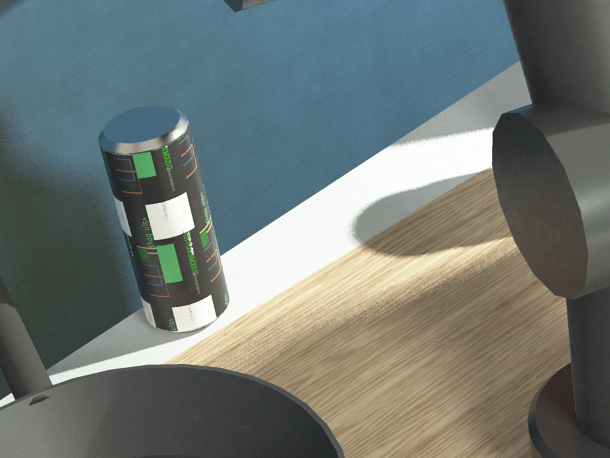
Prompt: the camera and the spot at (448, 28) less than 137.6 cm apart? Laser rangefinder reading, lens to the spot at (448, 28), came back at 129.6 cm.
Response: Yes.

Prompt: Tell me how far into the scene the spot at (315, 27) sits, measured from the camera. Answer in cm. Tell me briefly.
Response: That's 117.8 cm.

